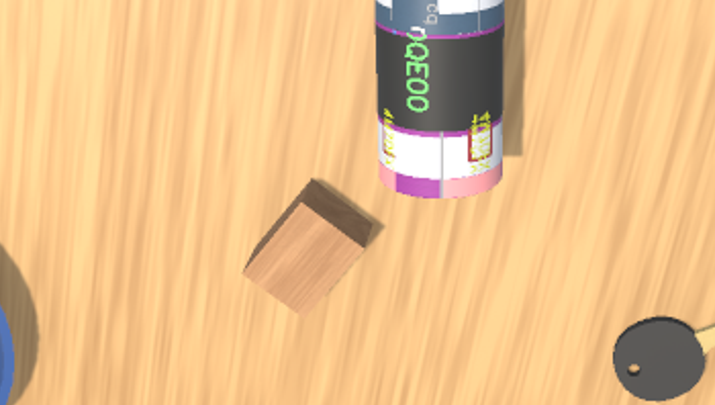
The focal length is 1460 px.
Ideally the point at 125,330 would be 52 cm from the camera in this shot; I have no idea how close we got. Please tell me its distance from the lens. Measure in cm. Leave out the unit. 44.7
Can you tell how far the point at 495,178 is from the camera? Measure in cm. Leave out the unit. 38.5
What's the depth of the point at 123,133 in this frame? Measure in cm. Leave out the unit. 42.1
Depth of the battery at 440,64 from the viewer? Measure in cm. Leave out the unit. 36.5
